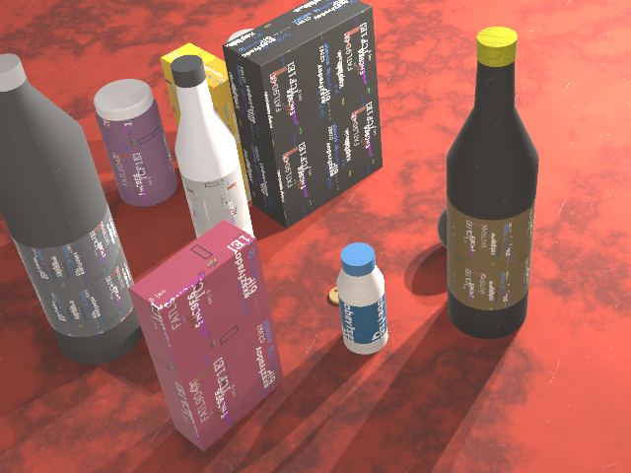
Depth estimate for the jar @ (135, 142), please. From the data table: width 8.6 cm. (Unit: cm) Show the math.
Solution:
Actual span = 8.6 cm, as given
Endpoints: (106, 152), (164, 134)
Span in pixels = sqrt((164 - 106)**2 + (152 - 134)**2) = 61 px
Focal length ~ 920 px
Depth = focal length * actual span / span in pixels = 920 * 8.6 / 61 = 129.7 cm
